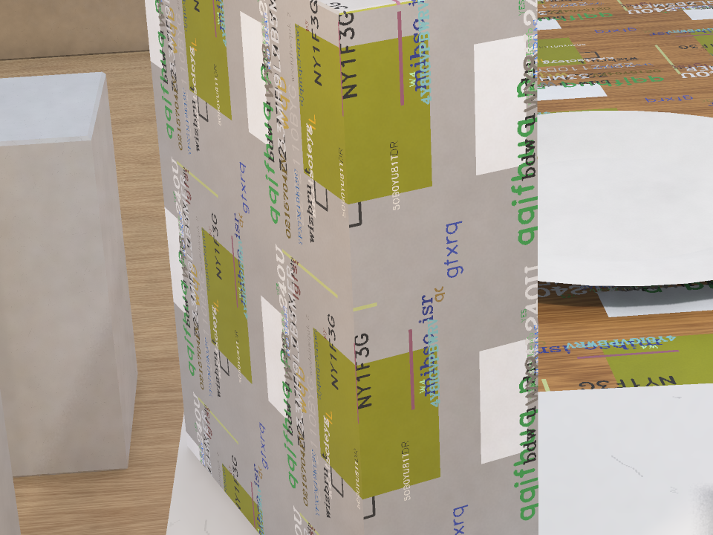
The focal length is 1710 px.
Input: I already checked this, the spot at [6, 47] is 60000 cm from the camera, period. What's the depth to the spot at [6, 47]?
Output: Roughly 348.6 cm. The 60000 cm figure must have the wrong number or unit.
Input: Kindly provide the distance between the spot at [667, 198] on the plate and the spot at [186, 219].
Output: Somewhere around 38 cm.
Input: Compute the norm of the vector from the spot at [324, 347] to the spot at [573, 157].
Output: About 49.5 cm, straight-line.
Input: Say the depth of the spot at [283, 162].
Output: Approximately 54.7 cm.
